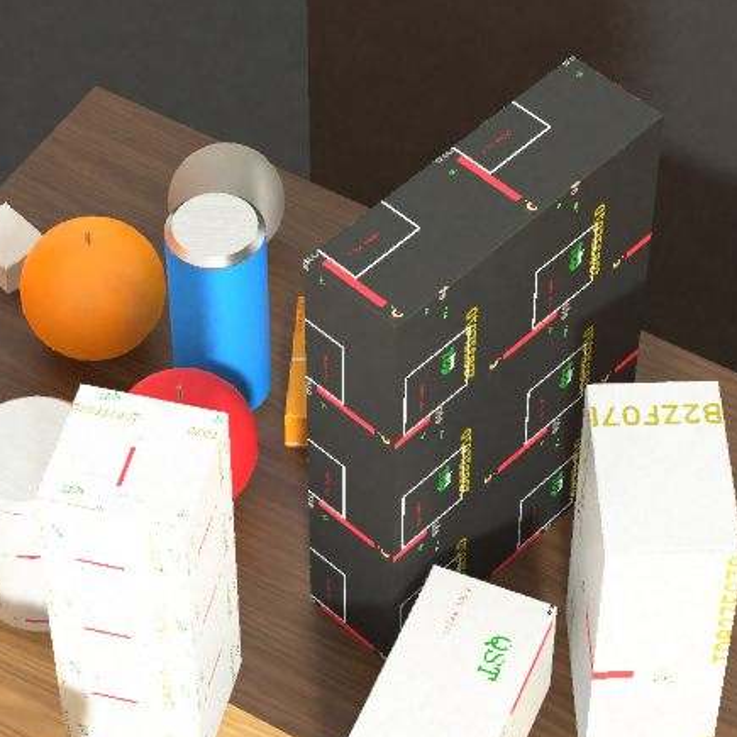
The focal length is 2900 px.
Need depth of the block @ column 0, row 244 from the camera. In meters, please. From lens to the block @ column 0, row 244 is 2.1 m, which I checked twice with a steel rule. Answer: 2.1
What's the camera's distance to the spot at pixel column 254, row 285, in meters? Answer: 1.94
